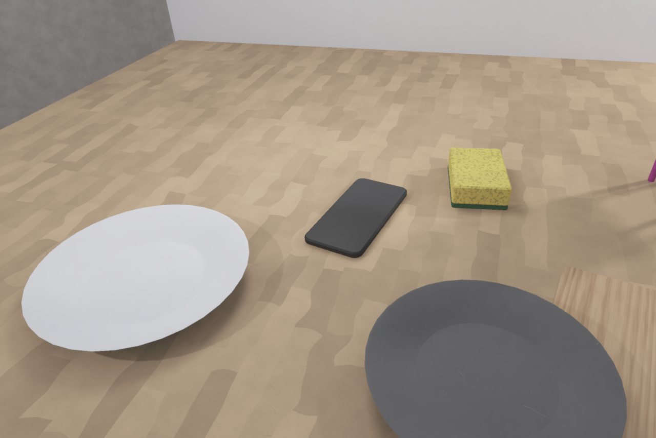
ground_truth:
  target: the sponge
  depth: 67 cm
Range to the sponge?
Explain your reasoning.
Depth = 67.0 cm (given)
Answer: 67.0 cm
